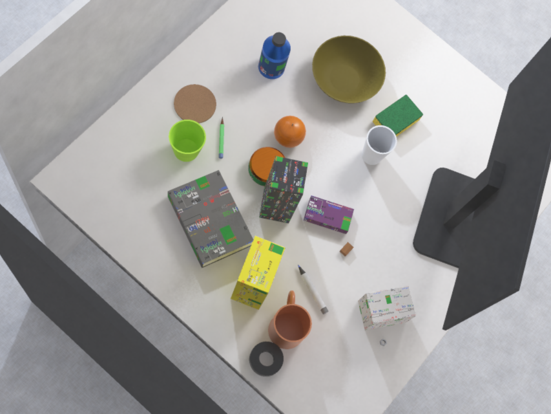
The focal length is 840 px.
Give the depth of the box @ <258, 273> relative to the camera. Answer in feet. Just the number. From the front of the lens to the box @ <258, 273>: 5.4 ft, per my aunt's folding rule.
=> 5.4
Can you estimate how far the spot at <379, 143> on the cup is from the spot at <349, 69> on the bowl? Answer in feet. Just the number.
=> 0.7
